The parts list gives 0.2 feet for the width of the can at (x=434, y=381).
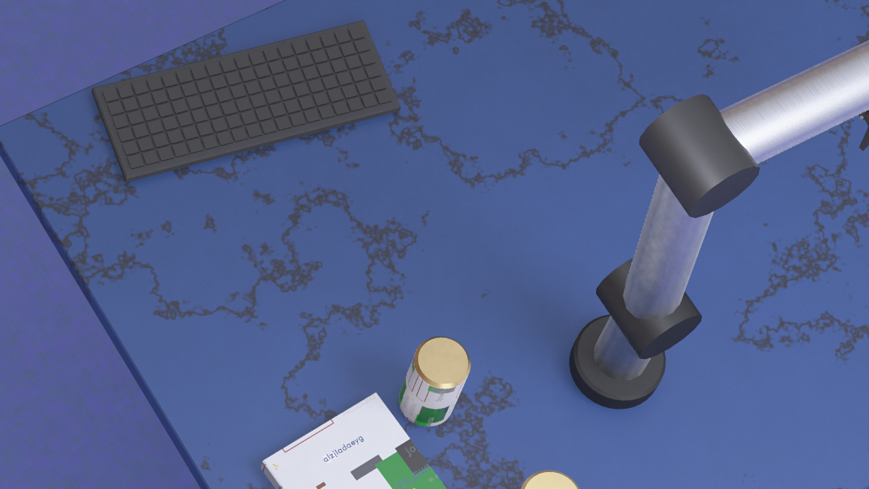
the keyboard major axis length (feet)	1.1
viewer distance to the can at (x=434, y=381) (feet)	10.3
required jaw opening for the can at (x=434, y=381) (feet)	0.2
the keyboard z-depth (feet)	11
